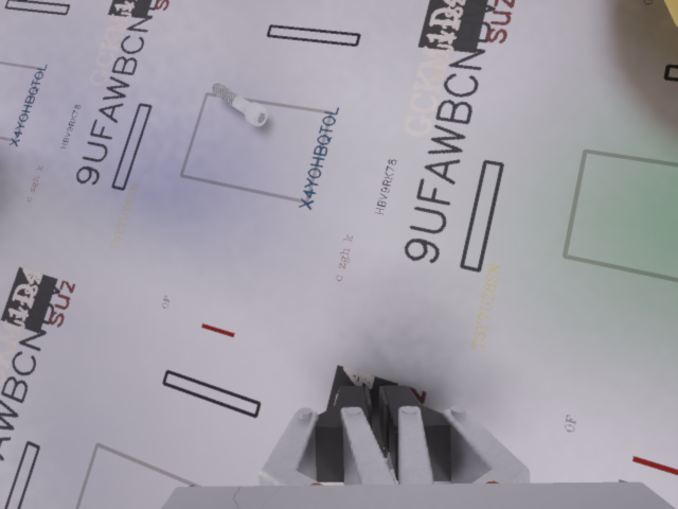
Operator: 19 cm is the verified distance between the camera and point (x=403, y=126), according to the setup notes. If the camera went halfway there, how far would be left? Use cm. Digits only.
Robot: 9.5
